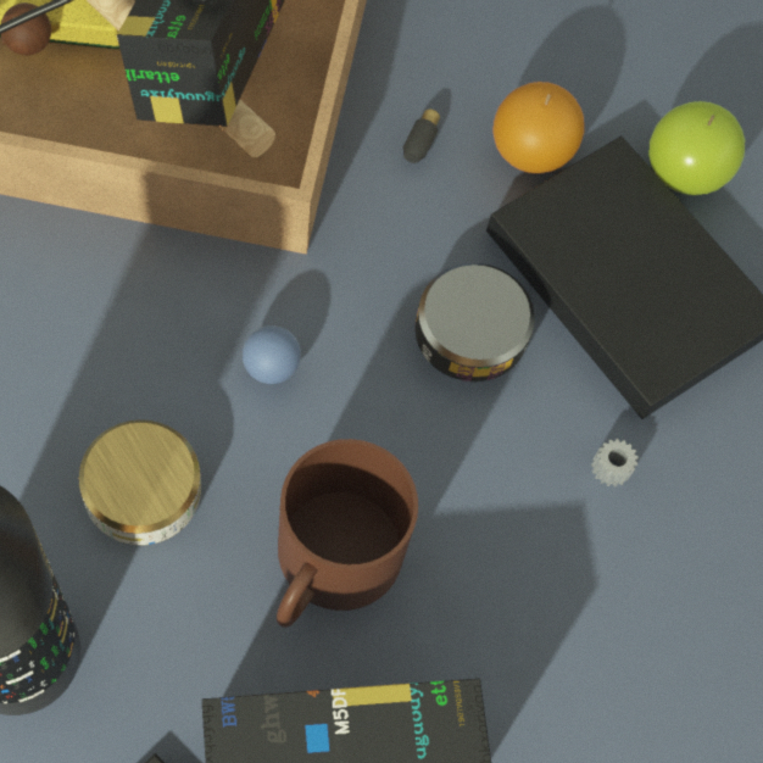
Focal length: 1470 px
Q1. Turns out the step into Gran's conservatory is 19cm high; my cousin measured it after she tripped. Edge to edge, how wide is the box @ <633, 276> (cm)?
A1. 13.3

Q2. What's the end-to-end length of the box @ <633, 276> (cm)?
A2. 19.3

